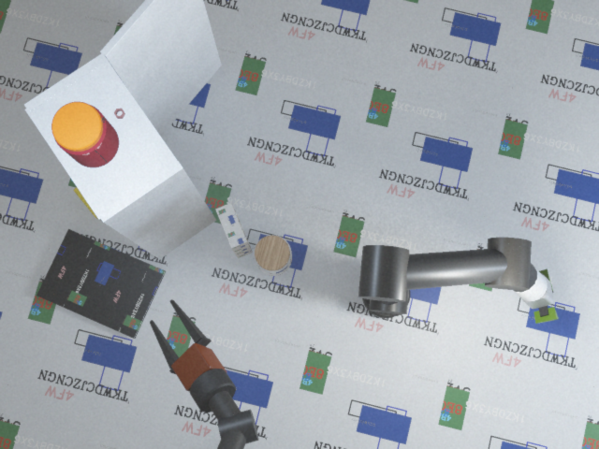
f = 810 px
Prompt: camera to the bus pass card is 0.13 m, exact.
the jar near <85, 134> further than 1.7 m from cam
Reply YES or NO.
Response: NO

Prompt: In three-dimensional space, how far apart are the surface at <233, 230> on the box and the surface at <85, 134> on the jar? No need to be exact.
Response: 0.5 m

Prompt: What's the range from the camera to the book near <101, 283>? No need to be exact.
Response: 1.9 m

